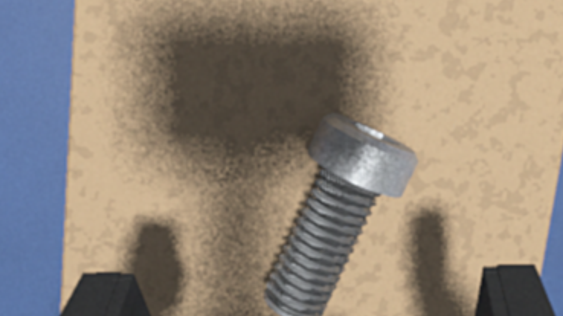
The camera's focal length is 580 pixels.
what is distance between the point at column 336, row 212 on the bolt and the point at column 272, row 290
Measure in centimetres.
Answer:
2.5
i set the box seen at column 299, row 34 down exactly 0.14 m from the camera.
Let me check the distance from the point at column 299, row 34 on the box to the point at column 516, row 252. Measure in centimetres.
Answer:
8.2
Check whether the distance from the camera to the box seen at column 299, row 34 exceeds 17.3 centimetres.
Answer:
Nope.
